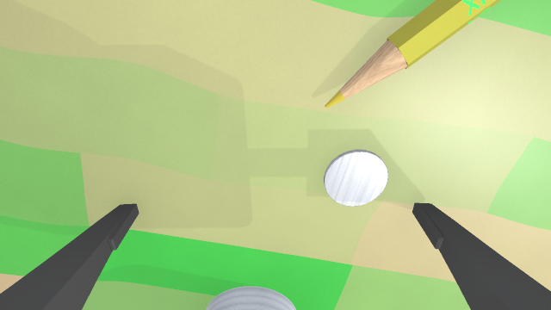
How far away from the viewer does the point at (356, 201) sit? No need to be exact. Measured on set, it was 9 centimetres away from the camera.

9 centimetres

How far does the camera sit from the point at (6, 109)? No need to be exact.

8 centimetres

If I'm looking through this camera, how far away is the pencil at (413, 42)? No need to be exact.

6 centimetres

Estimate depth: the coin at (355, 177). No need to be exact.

9 centimetres

